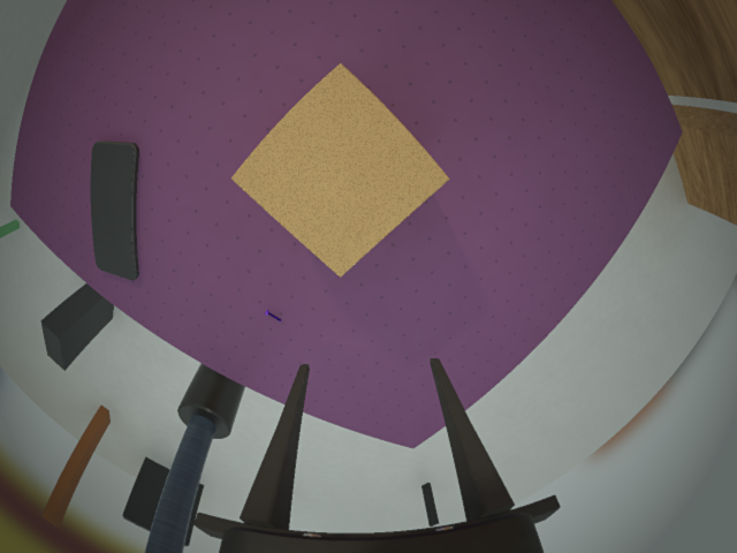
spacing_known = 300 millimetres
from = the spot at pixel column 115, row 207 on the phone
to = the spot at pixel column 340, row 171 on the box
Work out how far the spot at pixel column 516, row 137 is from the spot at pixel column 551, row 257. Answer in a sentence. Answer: It comes to 164 millimetres.
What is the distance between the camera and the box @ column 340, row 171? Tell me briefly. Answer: 178 millimetres from the camera.
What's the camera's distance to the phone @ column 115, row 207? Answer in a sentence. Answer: The depth is 247 millimetres.
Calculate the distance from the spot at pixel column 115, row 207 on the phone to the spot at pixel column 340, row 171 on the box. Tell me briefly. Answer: From what you told me, 300 millimetres.
